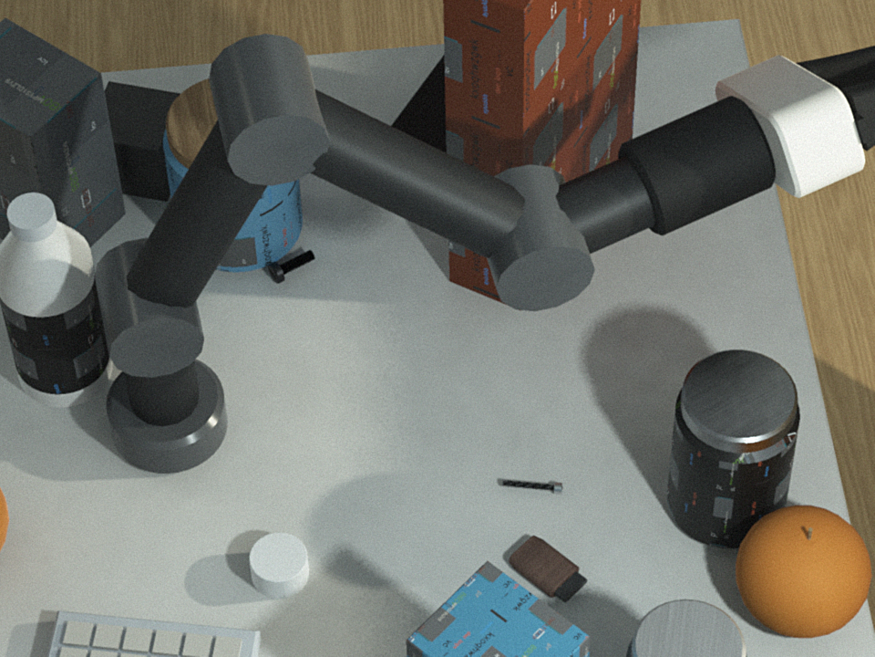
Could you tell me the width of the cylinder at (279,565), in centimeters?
About 4 cm.
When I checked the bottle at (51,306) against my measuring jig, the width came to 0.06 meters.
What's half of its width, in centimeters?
3 cm.
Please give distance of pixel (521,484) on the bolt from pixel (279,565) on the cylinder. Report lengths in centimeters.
About 16 cm.
